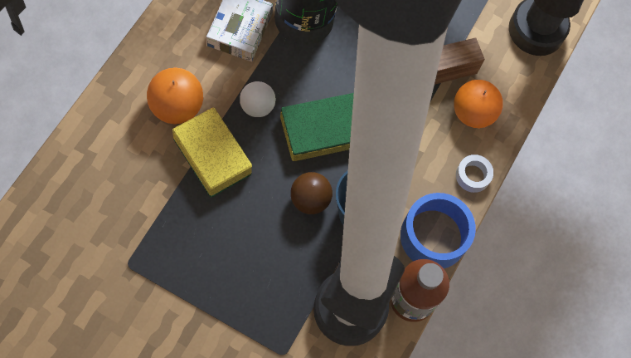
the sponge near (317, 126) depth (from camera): 51.8 inches
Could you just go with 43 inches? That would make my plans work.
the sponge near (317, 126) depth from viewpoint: 51.8 inches
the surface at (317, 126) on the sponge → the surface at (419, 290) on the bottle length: 11.2 inches
